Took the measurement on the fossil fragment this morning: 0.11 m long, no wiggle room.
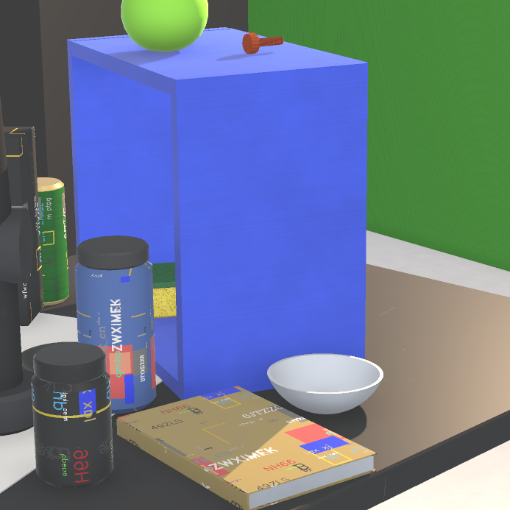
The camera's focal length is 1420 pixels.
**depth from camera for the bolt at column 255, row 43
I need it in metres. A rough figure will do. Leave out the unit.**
1.32

